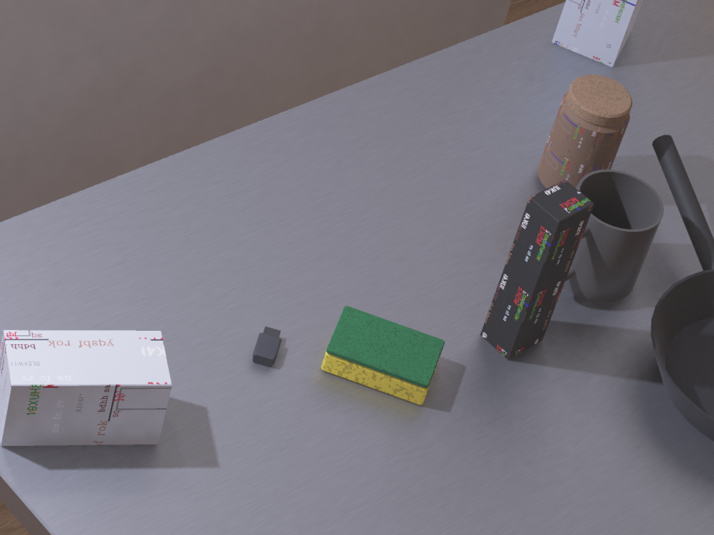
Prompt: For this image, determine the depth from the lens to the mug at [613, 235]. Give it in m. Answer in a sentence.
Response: It's roughly 2.4 m from the lens.

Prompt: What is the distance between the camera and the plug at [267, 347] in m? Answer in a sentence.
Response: The camera is 2.3 m from the plug at [267, 347].

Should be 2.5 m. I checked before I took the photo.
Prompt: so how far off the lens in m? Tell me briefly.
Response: Depth: 2.5 m.

